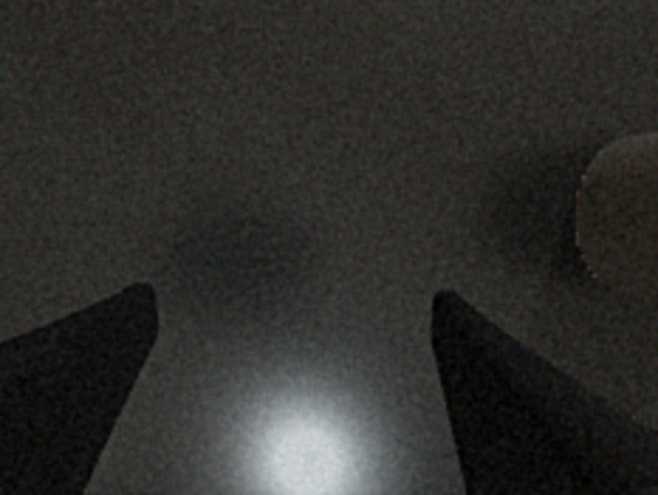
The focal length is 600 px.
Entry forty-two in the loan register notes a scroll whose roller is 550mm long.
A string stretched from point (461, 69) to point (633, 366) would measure 165mm.
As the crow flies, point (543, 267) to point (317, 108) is 119mm.
